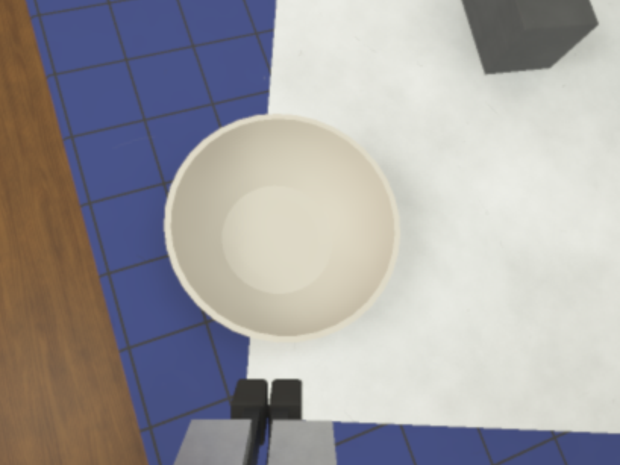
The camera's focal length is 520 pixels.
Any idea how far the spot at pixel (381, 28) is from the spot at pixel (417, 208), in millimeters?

129

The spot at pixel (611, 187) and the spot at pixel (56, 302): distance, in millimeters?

1026

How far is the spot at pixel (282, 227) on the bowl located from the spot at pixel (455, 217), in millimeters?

110

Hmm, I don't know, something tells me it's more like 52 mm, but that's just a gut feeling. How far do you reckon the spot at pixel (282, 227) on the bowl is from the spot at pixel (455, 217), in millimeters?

110

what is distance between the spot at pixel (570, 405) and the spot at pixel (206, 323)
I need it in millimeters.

215

